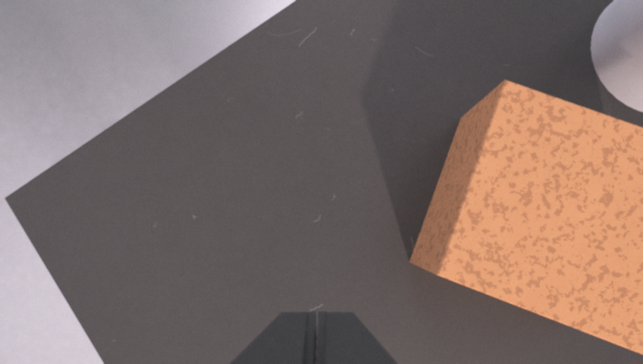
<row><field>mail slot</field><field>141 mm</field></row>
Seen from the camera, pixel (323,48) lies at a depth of 287 mm.
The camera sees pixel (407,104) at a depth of 281 mm.
